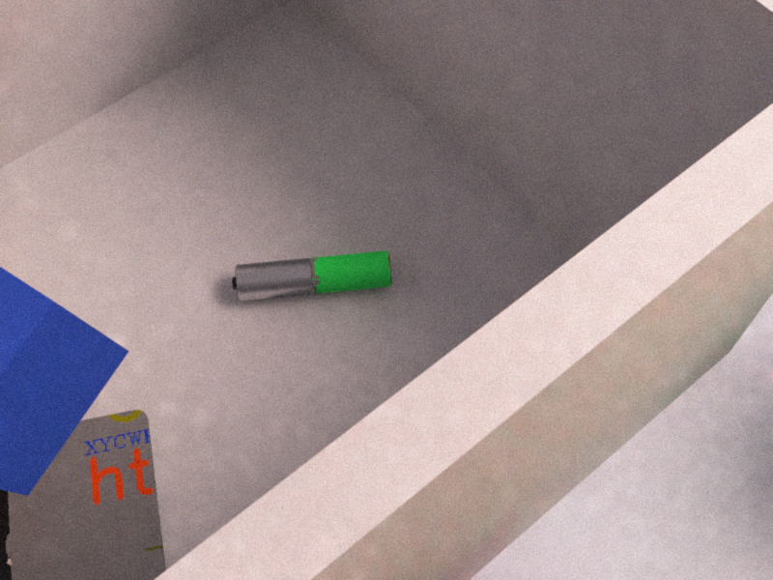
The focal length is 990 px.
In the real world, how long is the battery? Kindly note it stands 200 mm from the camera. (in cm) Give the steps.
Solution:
Distance = 20.0 cm (from the question)
Edges: (232, 283), (390, 268)
Span in the image = √((390 − 232)² + (283 − 268)²) = 159 px
Real span = distance × span in the image ÷ focal length = 20.0 × 159 ÷ 990 = 3.2 cm
